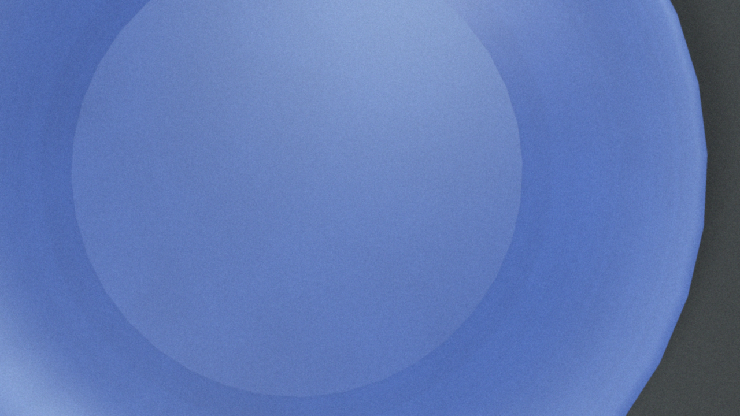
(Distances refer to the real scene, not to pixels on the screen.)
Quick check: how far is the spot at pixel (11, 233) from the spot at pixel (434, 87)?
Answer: approx. 11.4 centimeters
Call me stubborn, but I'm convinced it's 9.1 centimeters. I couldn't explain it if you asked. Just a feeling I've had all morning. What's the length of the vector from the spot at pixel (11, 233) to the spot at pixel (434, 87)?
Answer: approx. 11.4 centimeters
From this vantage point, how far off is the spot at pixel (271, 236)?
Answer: approx. 35.4 centimeters
